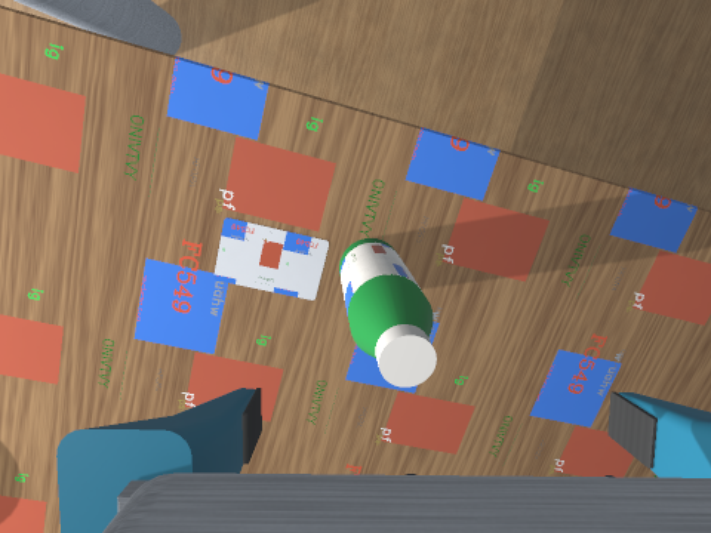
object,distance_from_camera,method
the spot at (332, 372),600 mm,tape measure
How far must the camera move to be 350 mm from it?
250 mm
